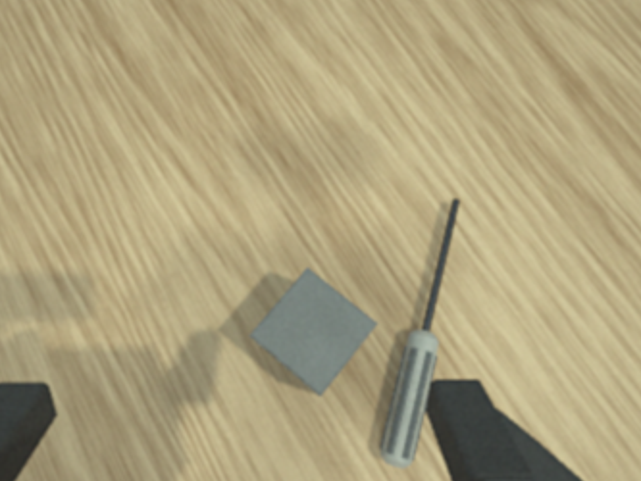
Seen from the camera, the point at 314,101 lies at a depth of 28.8 centimeters.
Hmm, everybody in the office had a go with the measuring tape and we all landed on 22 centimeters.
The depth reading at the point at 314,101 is 22 centimeters.
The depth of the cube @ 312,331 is 15.6 centimeters.
